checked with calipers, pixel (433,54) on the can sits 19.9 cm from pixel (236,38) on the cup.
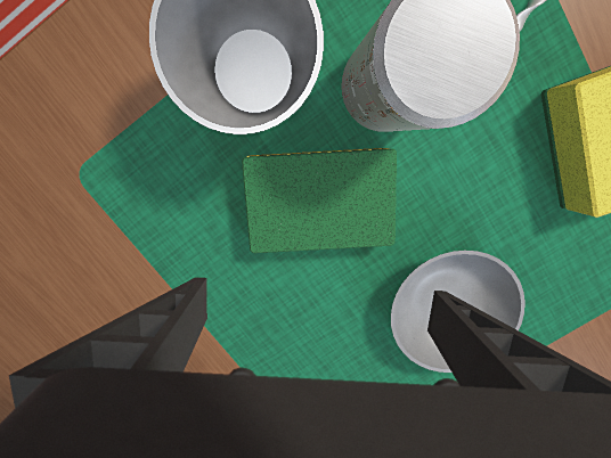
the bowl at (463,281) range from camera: 40.8 cm
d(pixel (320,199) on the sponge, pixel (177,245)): 15.9 cm
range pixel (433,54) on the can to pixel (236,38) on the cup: 19.9 cm
